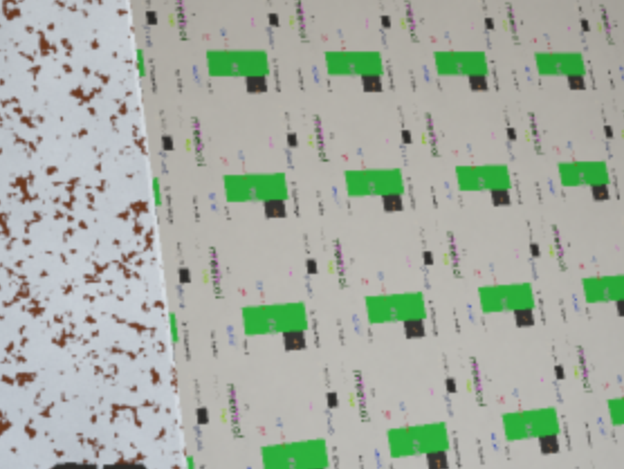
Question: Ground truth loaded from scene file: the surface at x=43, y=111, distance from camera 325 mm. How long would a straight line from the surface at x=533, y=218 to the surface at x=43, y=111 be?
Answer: 1550 mm

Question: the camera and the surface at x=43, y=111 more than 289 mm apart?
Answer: yes

